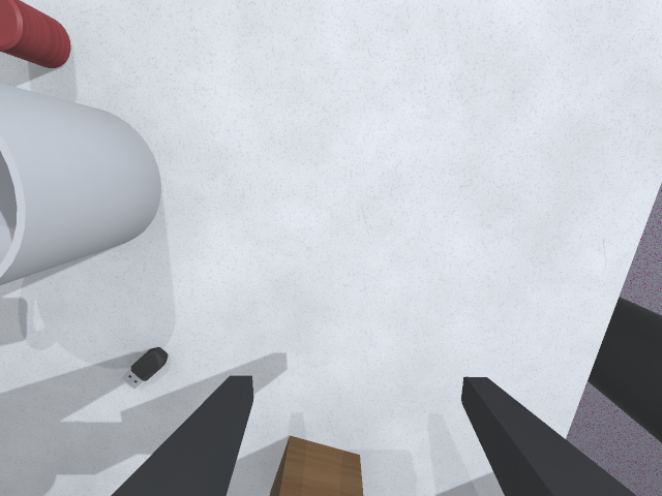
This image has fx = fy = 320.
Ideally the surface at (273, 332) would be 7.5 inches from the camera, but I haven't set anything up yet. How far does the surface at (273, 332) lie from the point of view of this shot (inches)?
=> 8.8
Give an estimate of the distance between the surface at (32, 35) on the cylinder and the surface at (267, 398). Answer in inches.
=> 9.9
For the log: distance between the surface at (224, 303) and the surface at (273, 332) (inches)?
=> 1.5
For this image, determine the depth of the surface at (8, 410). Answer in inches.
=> 9.5
